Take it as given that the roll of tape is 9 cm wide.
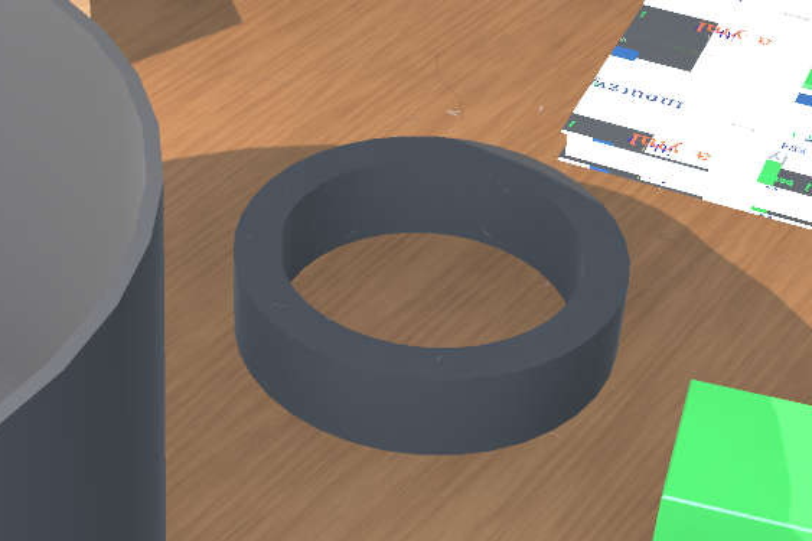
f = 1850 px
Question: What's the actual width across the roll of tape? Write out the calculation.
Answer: True span = 9.0 cm (given)
There's nothing to calculate: the width is 9.0 cm.
